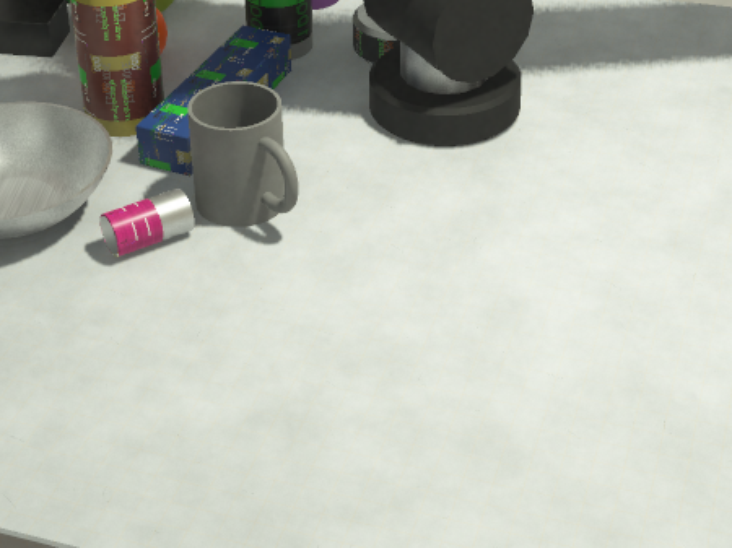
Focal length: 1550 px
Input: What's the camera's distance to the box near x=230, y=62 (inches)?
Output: 50.3 inches
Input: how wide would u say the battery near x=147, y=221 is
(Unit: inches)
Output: 1.2 inches
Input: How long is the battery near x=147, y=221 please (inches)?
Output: 2.6 inches
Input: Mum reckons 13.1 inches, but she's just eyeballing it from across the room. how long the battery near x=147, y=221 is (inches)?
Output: 2.6 inches
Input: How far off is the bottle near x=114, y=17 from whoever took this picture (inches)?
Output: 47.2 inches
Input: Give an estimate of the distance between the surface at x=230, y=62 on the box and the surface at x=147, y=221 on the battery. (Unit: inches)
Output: 8.5 inches
